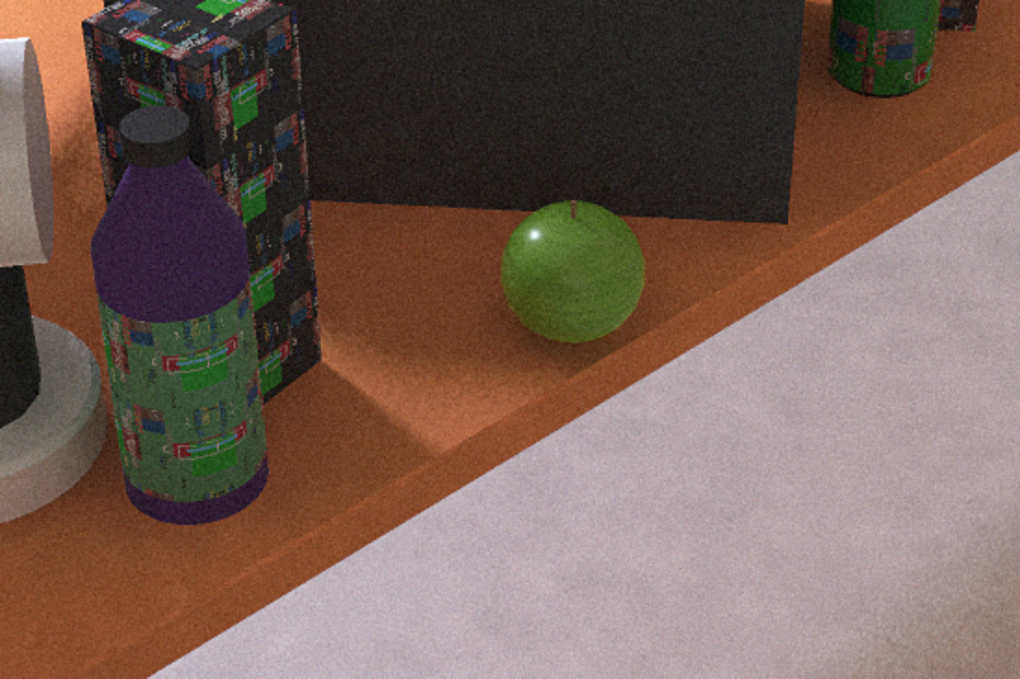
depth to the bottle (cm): 98.2
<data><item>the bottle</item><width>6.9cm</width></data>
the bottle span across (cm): 6.9
